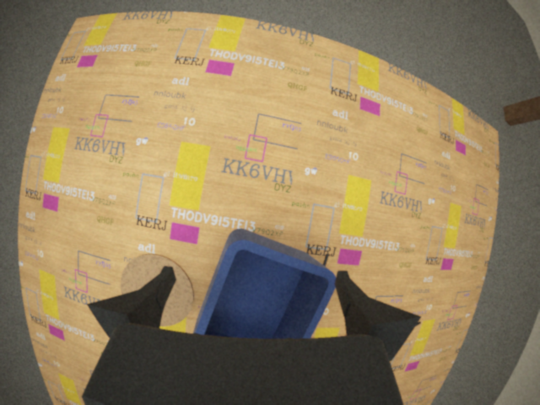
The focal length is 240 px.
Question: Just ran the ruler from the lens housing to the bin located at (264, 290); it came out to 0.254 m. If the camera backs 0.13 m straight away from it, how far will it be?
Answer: 0.384 m

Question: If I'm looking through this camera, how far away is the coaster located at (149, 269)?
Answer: about 0.233 m

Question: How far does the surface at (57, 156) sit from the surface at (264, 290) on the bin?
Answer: about 0.306 m

